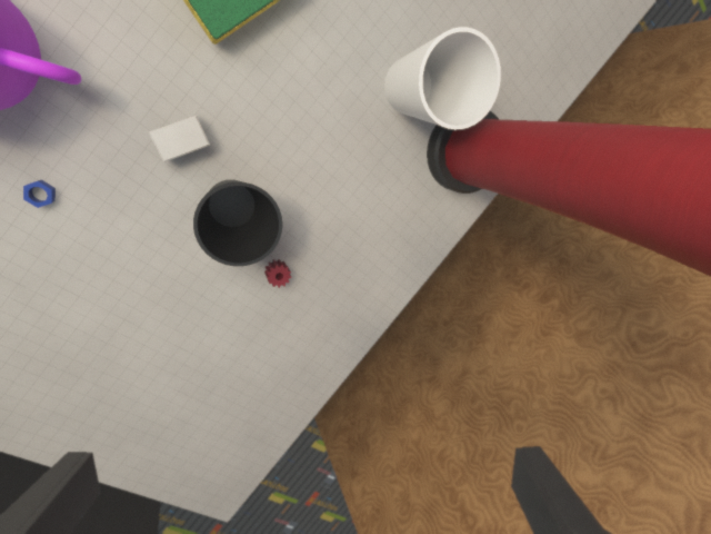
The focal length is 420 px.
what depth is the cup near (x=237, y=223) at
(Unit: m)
0.412
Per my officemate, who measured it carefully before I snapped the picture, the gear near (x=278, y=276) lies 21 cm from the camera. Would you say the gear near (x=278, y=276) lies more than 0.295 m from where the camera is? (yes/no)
No
